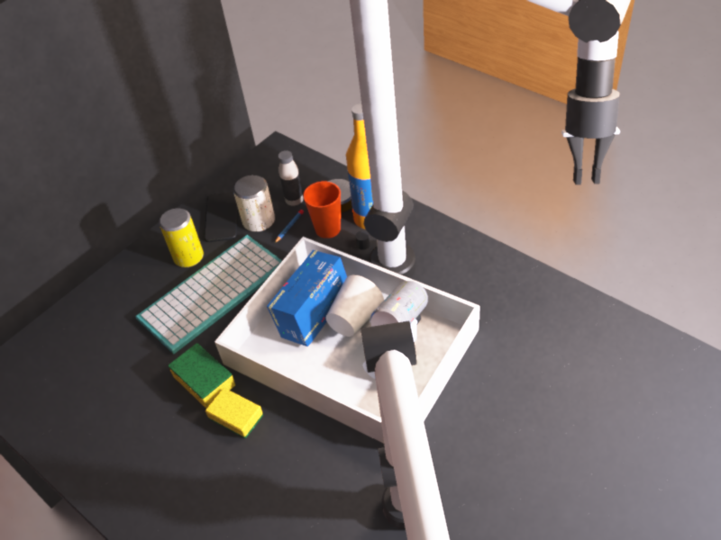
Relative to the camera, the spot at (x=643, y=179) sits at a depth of 2.74 m.
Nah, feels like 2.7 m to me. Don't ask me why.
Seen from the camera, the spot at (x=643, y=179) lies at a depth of 2.74 m.
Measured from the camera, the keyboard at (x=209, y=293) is 1.6 m away.
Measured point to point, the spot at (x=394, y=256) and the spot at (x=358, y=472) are 0.45 m apart.
